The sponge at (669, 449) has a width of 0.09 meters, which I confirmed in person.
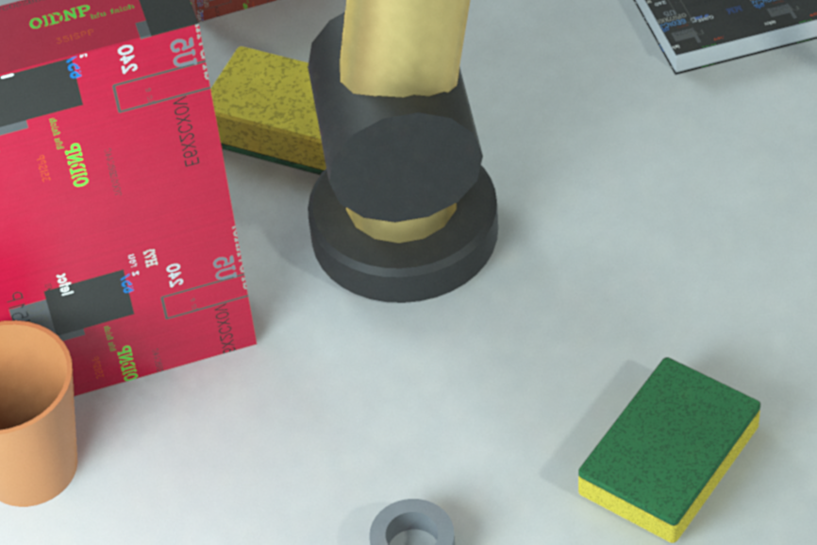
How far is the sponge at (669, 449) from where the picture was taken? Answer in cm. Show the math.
Real span = 9.0 cm (from the question)
Endpoints: (620, 413), (718, 482)
Apparent span = √((718 − 620)² + (482 − 413)²) = 120 px
Focal length ≈ 2120 px
Distance from the camera = focal length × real span / apparent span = 2120 × 9.0 / 120 = 159.0 cm
